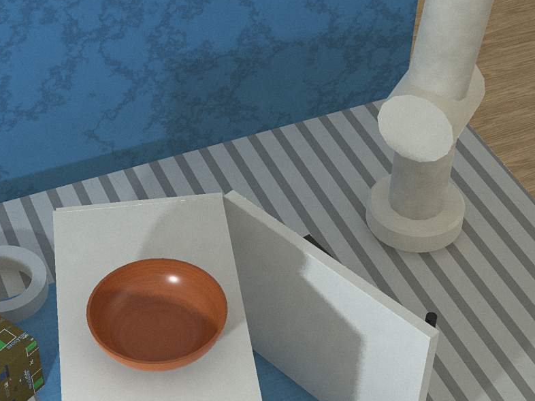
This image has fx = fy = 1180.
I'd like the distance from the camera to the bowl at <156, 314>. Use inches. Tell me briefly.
Maybe 43.5in.
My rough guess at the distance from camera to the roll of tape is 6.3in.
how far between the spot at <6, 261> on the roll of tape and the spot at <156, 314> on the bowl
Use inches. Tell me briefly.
My estimate is 15.3in.
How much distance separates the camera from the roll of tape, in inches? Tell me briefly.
Approximately 56.6in.
